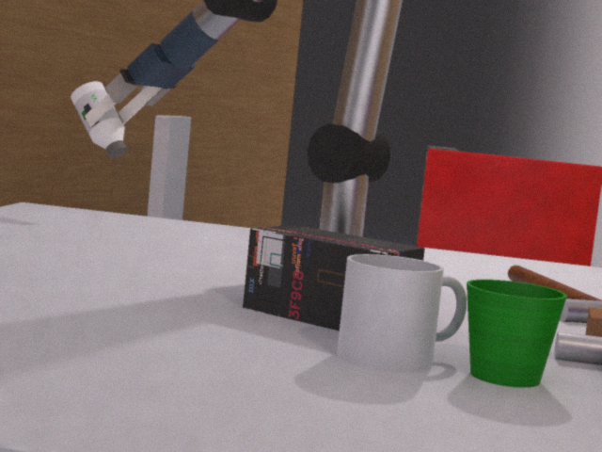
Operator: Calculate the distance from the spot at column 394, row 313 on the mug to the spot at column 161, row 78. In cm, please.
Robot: 74.4 centimeters.
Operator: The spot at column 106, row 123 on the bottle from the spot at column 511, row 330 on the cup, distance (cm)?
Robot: 86.4 centimeters.
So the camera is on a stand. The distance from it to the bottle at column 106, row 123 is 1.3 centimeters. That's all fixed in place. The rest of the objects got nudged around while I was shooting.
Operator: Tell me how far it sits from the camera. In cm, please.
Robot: About 153.2 centimeters, going by the photo. Is 1.3 centimeters a typo?
